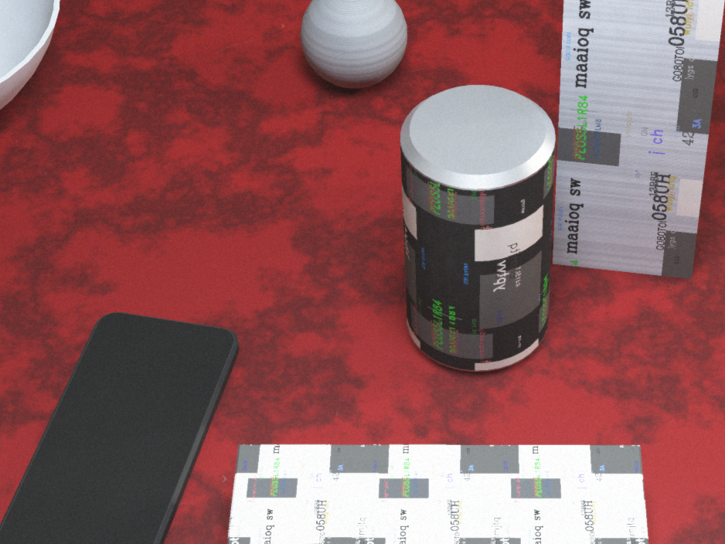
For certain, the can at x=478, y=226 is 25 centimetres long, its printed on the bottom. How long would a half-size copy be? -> 12.5 centimetres
